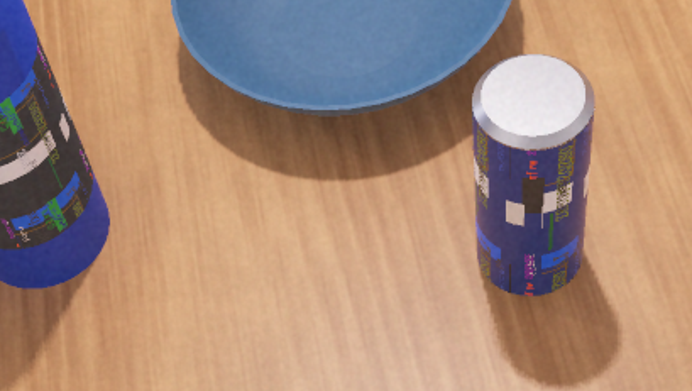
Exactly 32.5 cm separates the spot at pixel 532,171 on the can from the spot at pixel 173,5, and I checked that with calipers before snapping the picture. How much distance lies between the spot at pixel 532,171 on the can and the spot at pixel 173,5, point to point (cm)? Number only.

32.5

